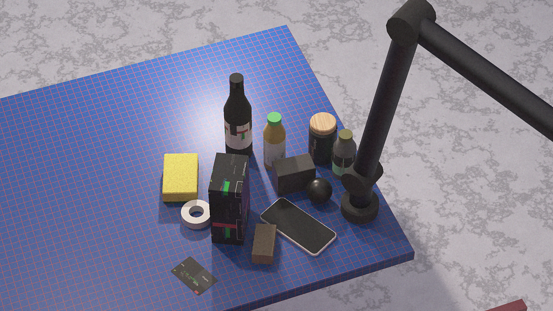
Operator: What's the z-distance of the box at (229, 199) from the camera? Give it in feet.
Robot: 7.9
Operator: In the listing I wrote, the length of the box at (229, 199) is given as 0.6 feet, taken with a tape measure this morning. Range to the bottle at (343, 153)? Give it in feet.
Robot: 7.8
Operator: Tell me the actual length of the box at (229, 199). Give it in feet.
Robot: 0.6
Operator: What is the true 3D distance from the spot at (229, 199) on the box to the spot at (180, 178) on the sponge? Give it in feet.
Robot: 0.7
